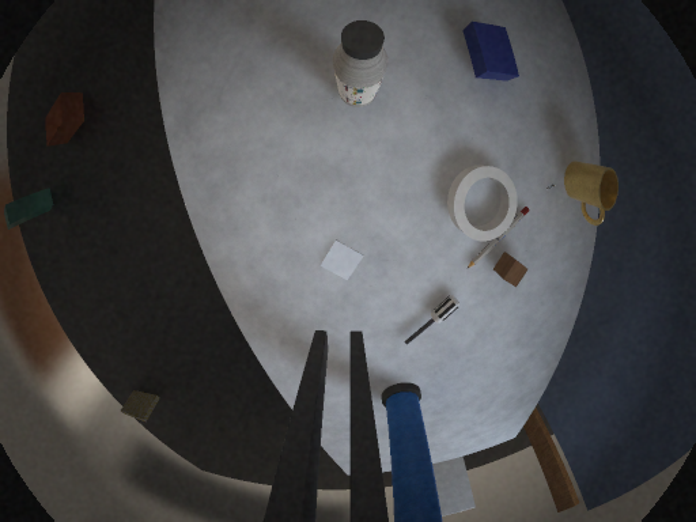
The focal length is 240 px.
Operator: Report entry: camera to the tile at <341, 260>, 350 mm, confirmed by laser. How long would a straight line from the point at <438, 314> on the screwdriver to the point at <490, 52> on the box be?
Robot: 397 mm
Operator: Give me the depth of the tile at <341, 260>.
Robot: 350 mm
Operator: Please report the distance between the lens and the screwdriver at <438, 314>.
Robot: 368 mm
